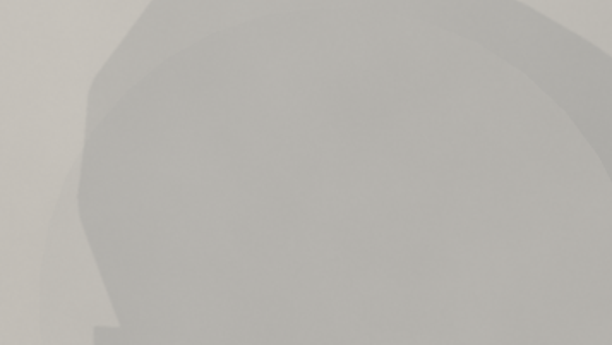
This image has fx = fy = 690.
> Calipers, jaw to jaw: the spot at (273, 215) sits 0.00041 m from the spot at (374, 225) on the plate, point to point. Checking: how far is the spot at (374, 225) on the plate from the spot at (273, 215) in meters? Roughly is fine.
It looks closer to 0.02 m, so I'd double-check that 0.00041 m.
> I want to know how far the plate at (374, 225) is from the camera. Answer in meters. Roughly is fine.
0.15 m.
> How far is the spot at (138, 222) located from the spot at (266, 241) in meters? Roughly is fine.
0.03 m.
